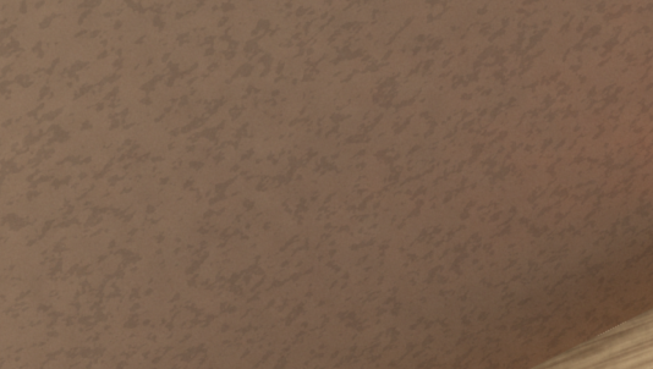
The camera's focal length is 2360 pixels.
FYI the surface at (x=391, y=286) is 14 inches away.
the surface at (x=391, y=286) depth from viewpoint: 14 inches
